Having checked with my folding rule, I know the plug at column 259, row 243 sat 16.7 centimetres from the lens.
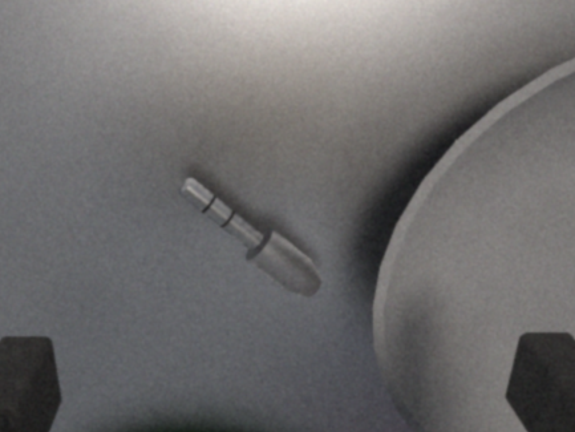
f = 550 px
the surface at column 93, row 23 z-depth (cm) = 14.7
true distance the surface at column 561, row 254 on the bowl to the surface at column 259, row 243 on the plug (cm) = 9.5
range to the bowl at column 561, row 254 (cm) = 18.2
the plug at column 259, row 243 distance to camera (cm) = 16.7
